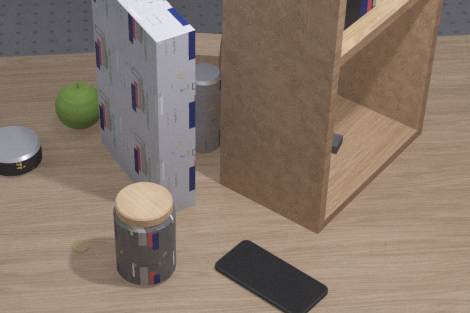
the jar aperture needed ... 0.08 m
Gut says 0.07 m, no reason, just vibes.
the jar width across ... 0.08 m
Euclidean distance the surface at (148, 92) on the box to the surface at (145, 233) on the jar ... 0.19 m
